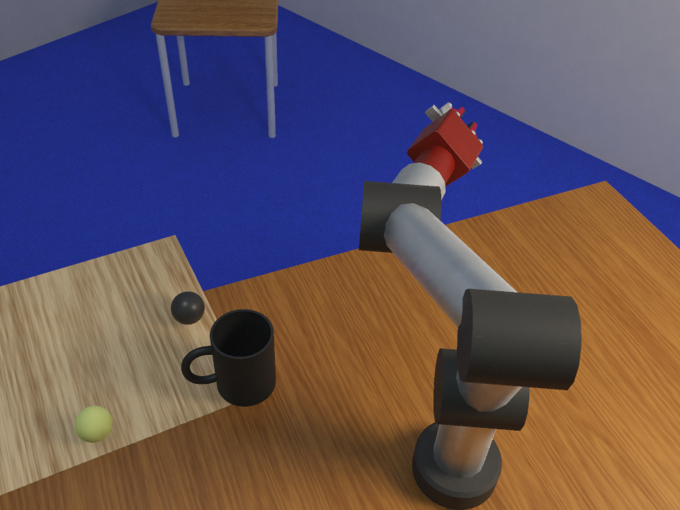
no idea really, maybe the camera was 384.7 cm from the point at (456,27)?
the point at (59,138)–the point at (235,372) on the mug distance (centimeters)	224.9
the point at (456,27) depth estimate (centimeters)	290.2
